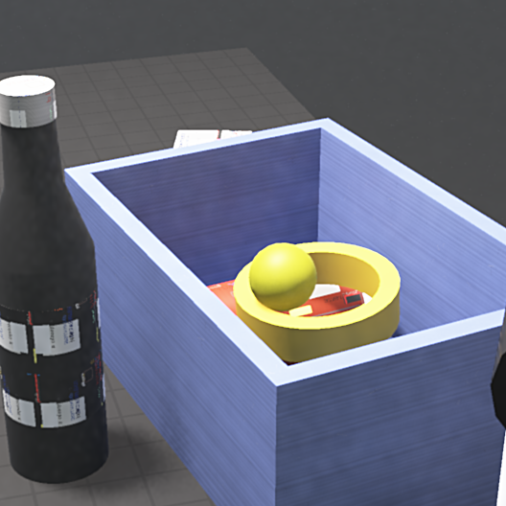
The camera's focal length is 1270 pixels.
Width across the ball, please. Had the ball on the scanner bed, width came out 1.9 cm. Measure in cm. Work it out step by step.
True size ≈ 1.9 cm (your figure)
No estimate is needed, so the answer is 1.9 cm.
